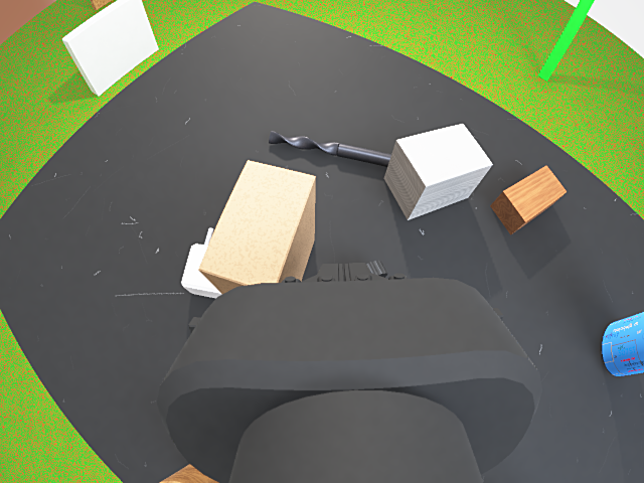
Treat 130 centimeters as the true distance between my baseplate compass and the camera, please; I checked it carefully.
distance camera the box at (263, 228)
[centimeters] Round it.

It's about 16 centimeters away.

